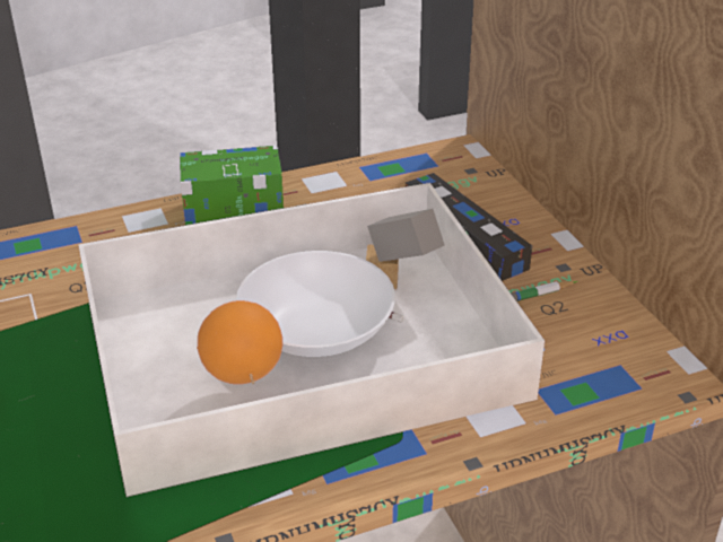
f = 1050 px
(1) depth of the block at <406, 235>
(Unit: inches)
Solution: 43.4
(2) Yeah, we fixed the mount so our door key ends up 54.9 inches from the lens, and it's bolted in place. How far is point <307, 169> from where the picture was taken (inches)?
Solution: 54.9
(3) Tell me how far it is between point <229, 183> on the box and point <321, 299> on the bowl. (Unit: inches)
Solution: 7.8
